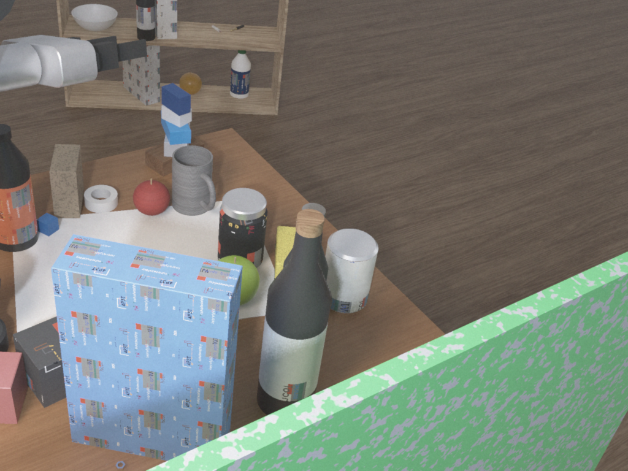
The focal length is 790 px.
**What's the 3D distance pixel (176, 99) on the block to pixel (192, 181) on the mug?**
16.2 cm

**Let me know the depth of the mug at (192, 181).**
128 cm

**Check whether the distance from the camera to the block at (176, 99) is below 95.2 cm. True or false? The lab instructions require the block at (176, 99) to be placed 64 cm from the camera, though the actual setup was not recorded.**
False

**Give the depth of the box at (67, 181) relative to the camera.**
123.5 cm

